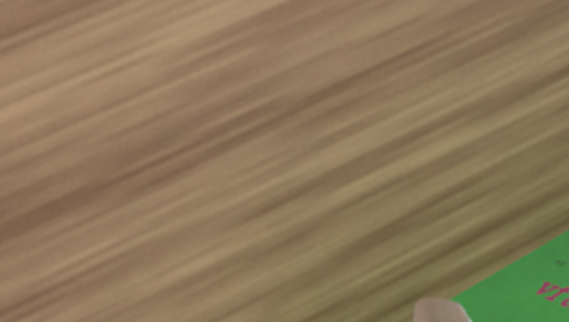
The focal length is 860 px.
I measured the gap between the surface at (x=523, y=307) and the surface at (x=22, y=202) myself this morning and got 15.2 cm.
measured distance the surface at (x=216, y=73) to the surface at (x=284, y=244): 5.7 cm.
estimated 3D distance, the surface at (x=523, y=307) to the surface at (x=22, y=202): 15.2 cm.
